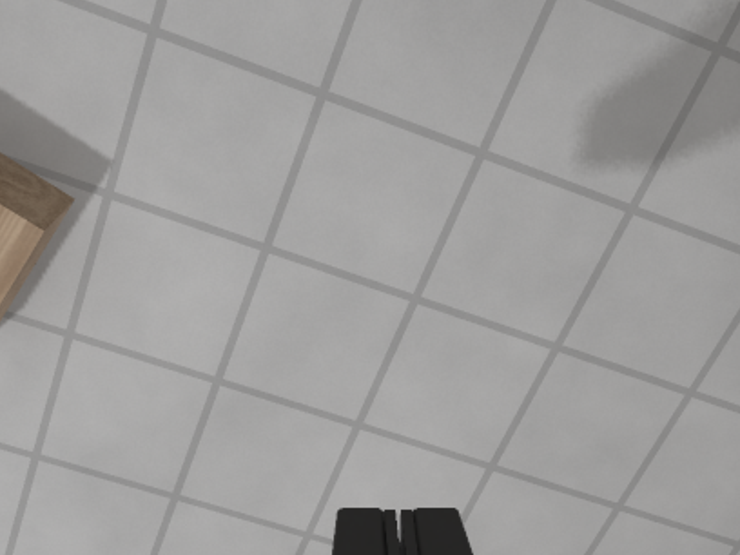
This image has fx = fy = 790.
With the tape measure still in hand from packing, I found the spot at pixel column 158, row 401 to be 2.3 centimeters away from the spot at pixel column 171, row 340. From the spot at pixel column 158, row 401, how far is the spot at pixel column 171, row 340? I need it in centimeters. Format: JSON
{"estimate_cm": 2.3}
